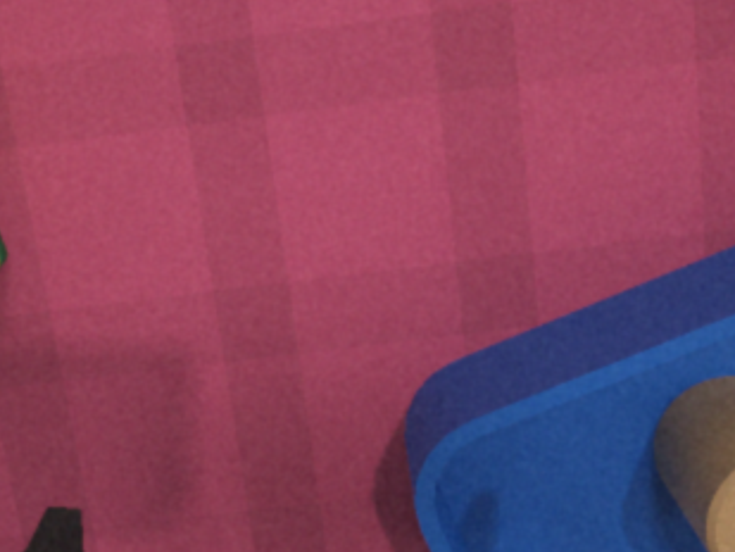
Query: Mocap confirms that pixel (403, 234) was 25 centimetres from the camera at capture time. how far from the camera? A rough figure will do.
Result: 25 centimetres
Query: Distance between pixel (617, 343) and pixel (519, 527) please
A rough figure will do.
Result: 6 centimetres
